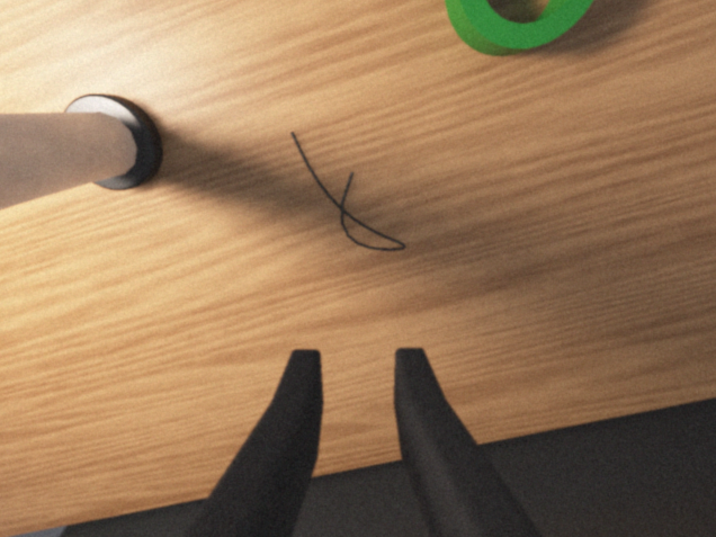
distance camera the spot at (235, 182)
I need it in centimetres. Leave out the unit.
38.8
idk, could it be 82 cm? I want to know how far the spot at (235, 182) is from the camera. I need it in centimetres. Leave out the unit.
38.8
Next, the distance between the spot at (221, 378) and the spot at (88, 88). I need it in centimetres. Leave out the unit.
35.3
